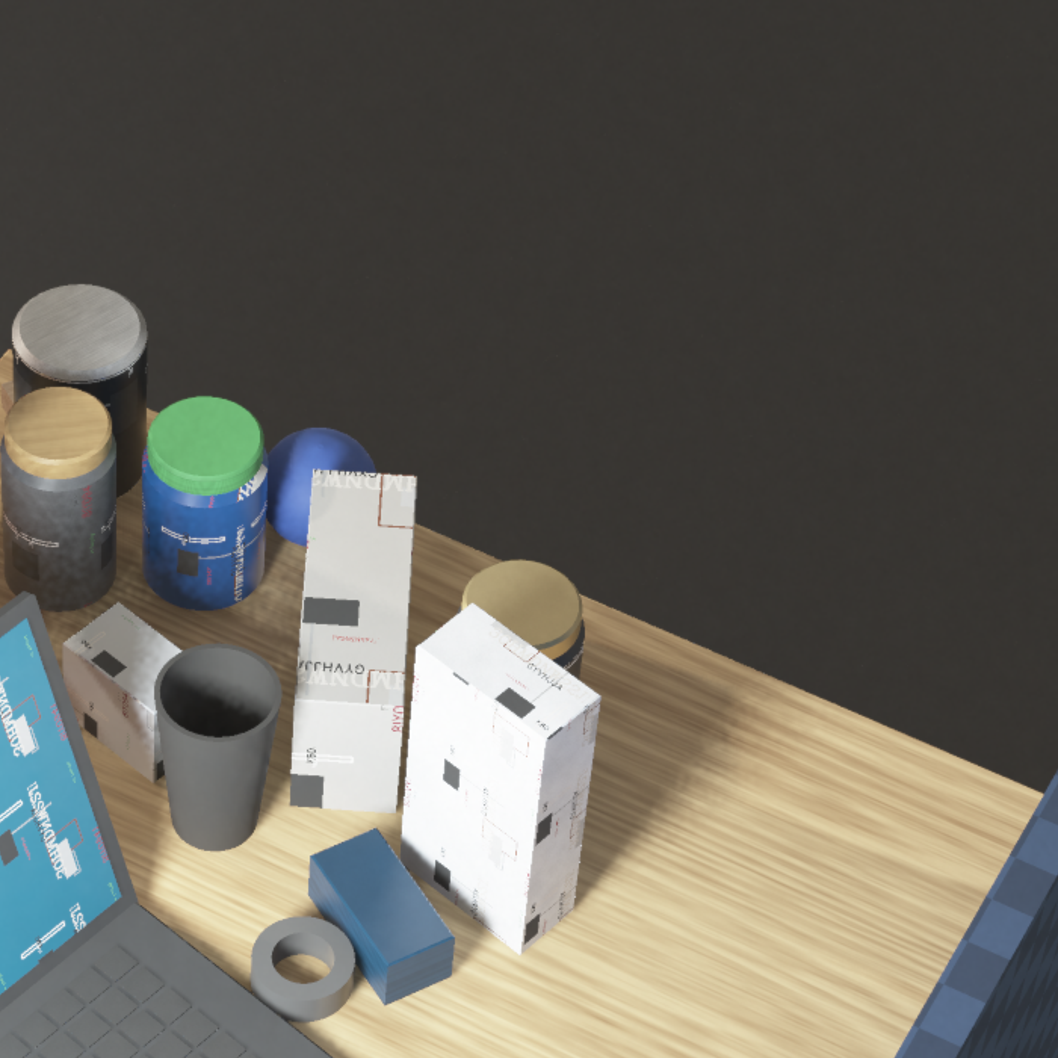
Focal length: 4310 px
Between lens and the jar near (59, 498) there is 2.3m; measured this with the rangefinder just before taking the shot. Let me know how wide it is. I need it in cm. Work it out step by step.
Distance = 230.0 cm, as given
Edges: (2, 499), (115, 499)
Size in the image = 115 - 2 = 113 px
True size = distance · size in the image / focal length = 230.0 · 113 / 4310 = 6.0 cm
